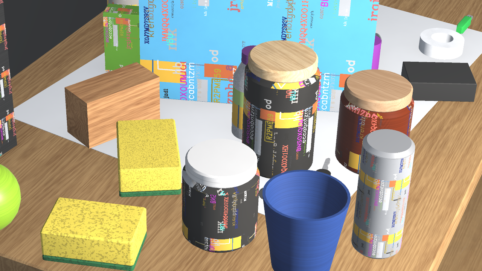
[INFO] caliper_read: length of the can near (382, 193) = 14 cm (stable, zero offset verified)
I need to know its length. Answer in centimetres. 14 cm
